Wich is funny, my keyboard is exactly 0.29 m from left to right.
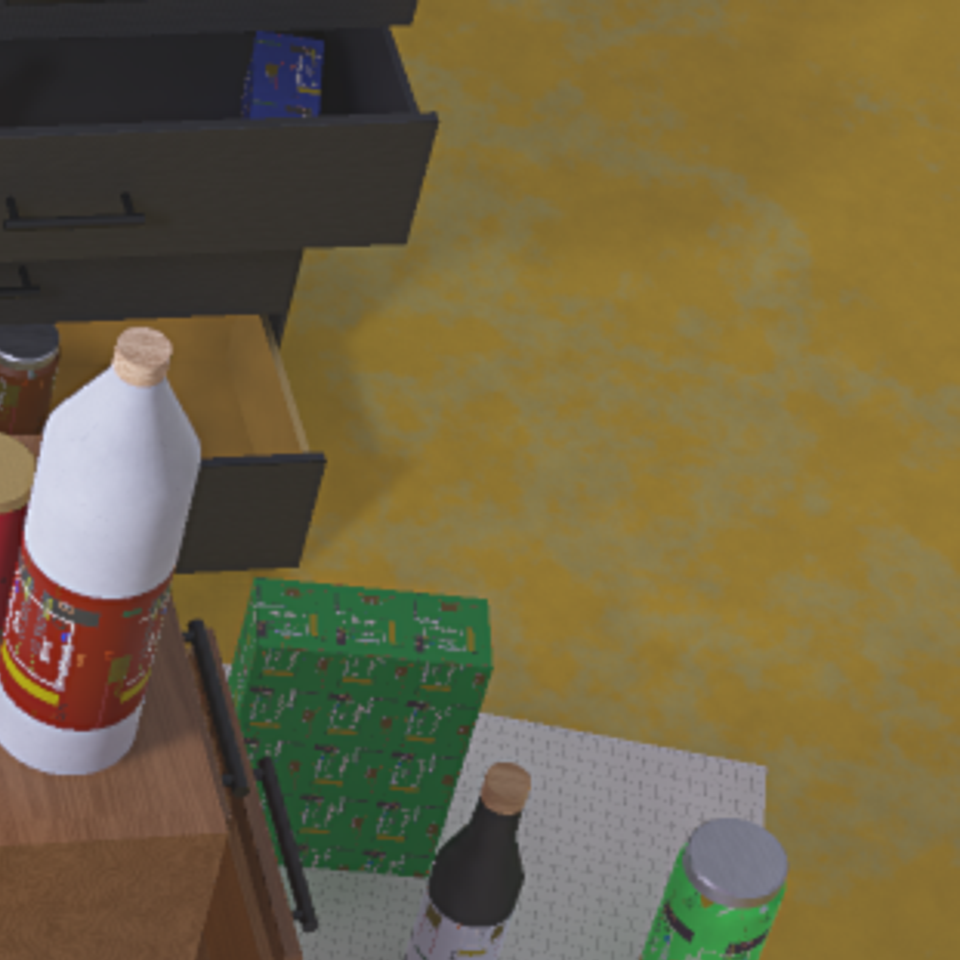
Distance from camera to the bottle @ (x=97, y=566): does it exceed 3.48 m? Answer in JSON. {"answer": false}
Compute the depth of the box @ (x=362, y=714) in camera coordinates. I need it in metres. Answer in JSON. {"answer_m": 3.5}
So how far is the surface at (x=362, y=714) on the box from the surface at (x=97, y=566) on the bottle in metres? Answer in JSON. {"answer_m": 0.6}
